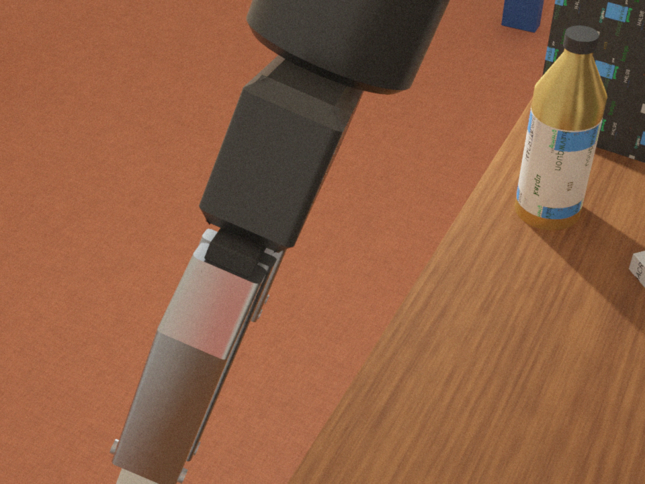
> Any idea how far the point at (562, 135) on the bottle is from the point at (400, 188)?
58.3 inches
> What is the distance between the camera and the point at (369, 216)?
89.5 inches
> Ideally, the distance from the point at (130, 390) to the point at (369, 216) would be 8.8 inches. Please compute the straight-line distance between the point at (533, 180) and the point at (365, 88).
26.9 inches
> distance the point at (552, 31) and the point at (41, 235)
60.9 inches
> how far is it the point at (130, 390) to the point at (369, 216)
29.1 inches
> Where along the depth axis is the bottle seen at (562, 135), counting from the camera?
34.6 inches
